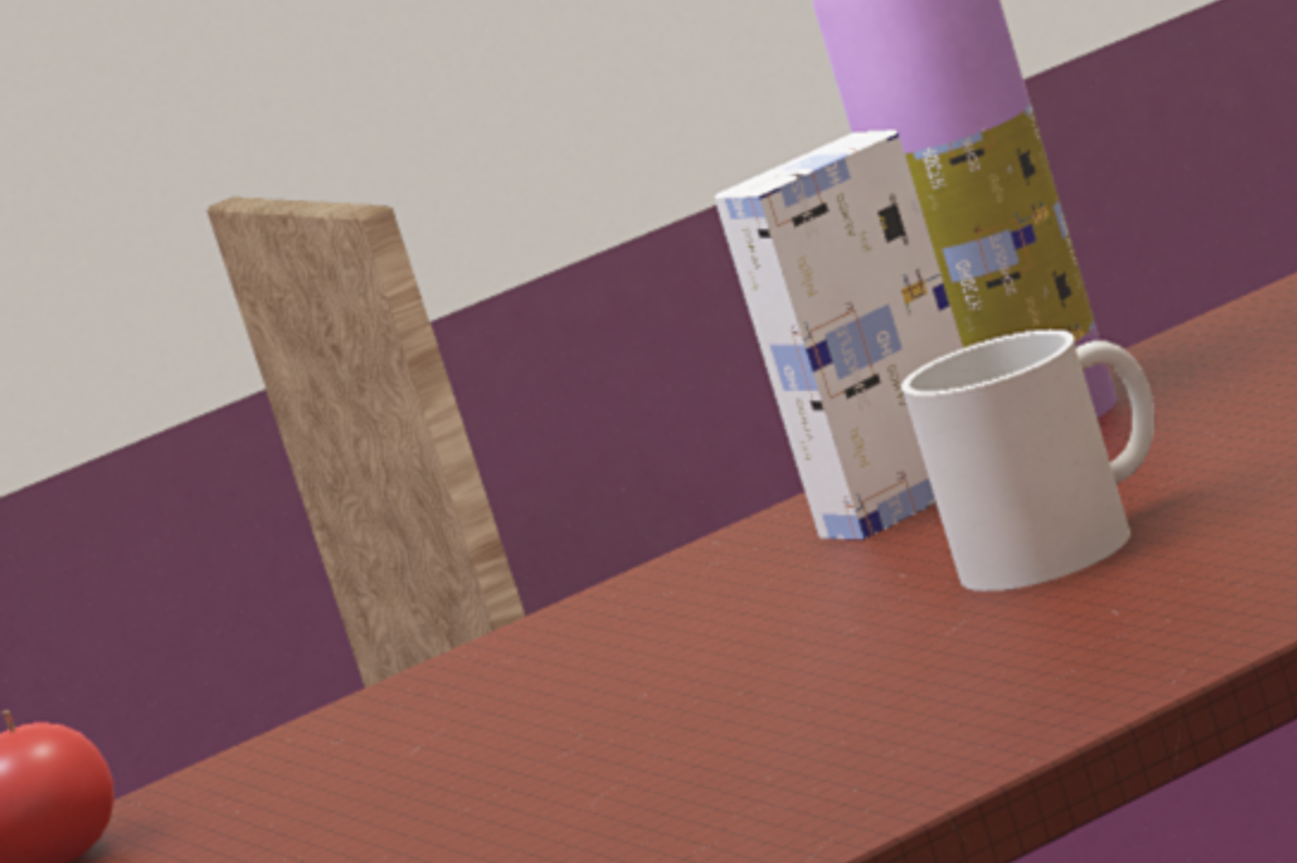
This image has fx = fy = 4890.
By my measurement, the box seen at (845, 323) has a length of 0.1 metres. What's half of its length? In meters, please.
0.05 metres.

